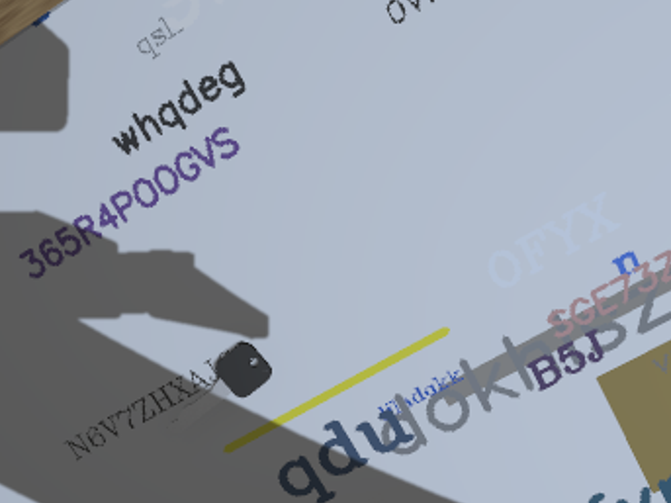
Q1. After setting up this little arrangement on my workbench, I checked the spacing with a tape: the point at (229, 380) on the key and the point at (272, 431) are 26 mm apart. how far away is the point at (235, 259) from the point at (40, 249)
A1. 70 mm

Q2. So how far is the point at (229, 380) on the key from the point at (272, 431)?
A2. 26 mm

